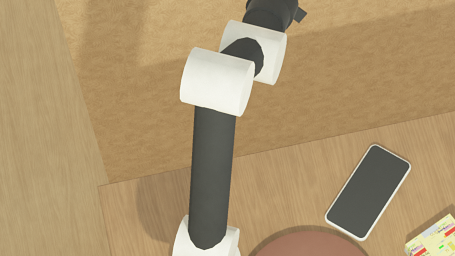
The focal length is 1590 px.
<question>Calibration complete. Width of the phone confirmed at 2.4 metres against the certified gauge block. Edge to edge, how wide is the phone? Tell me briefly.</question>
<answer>2.4 metres can't be right. It looks like about 0.07 metres.</answer>
